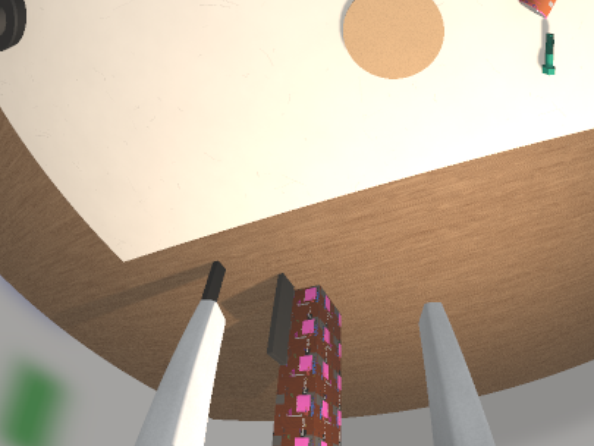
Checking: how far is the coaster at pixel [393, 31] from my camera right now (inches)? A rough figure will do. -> 11 inches
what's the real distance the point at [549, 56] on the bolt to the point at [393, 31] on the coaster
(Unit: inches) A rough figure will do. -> 7 inches
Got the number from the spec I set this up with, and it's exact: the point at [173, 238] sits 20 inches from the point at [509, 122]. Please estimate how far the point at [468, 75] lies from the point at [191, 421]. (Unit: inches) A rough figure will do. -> 14 inches
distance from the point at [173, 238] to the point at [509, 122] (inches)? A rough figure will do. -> 20 inches
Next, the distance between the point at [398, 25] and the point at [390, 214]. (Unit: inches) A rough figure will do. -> 53 inches
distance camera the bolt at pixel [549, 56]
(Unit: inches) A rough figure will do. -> 10 inches
